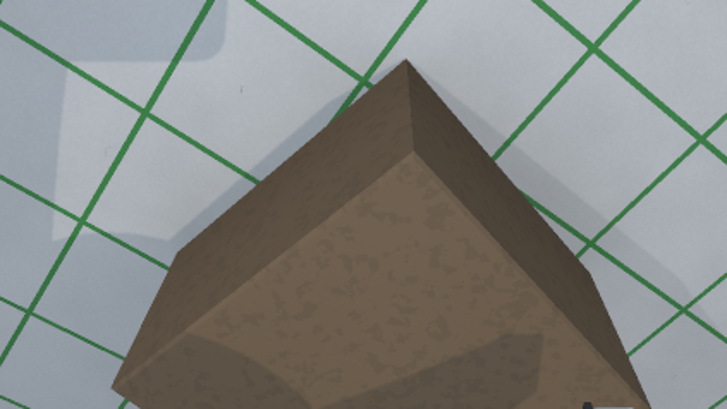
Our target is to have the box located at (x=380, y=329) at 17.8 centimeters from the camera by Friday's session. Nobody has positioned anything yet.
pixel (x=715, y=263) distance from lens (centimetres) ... 18.5
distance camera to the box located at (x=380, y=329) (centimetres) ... 13
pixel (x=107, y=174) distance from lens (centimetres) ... 17.7
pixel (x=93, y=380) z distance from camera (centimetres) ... 21.3
